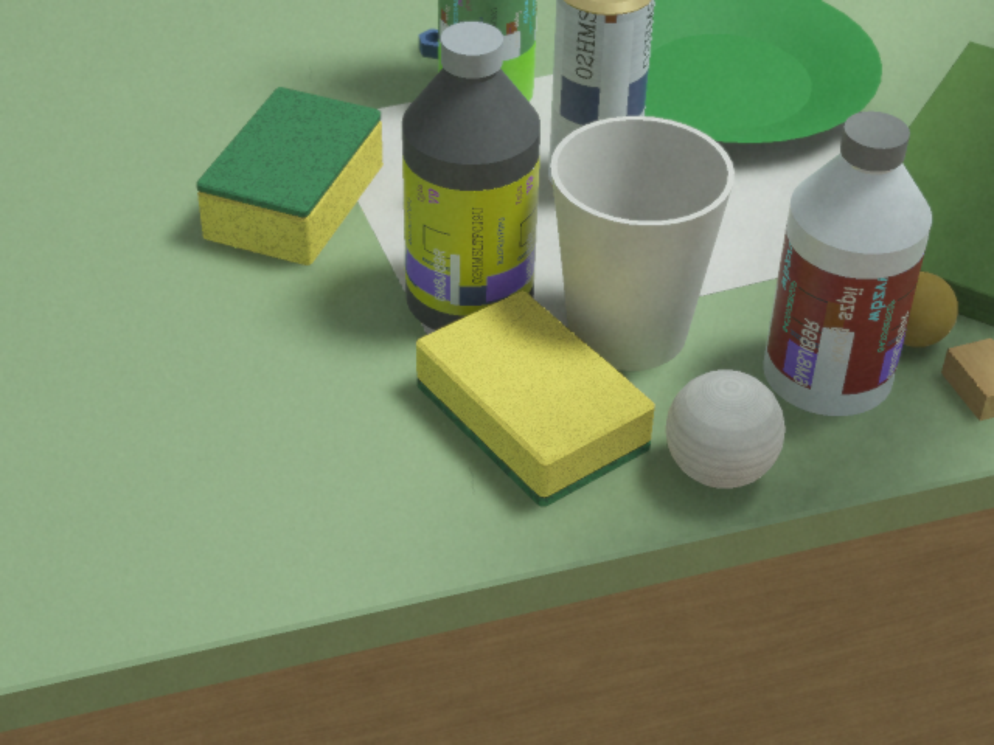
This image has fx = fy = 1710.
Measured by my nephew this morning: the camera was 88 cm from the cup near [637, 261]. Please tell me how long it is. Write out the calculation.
Distance from the camera = 88.0 cm (from the question)
Edges: (589, 346), (658, 118)
Size in the image = √((658 - 589)² + (346 - 118)²) = 238 px
Real size = distance from the camera · size in the image / focal length = 88.0 · 238 / 1710 = 12.2 cm
